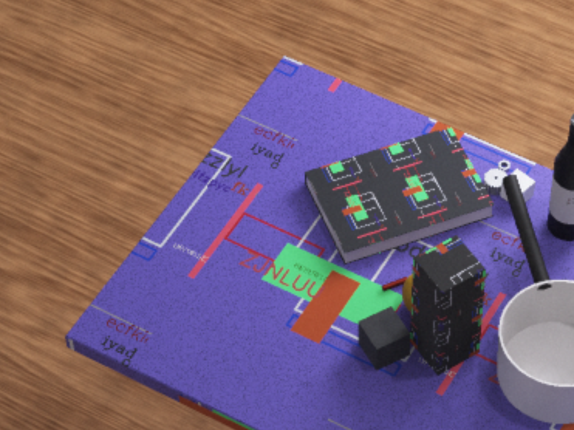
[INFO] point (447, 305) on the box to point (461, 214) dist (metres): 0.28
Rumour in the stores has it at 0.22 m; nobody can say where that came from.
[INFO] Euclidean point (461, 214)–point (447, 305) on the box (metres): 0.28
